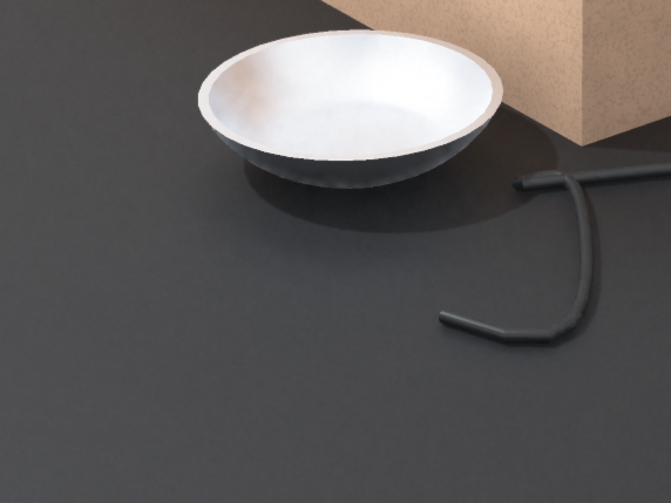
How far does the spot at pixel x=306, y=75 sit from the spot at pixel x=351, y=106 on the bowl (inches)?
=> 0.6 inches
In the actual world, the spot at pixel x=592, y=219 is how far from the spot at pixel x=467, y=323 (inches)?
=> 2.8 inches
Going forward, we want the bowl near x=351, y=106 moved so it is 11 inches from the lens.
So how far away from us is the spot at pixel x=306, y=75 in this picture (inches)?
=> 35.1 inches
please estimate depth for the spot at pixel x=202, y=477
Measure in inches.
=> 28.5 inches
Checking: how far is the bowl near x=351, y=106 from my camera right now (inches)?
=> 35 inches
